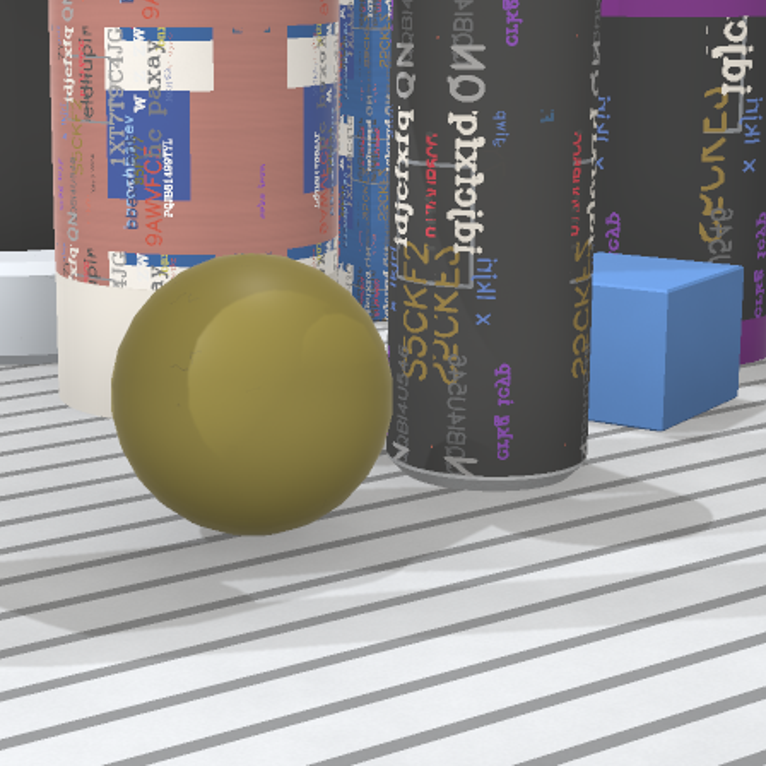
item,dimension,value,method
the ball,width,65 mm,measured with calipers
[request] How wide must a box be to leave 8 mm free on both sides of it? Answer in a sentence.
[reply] It works out to 81 mm.
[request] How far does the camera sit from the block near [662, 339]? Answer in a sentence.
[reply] The z-distance from the camera to the block near [662, 339] is 550 mm.
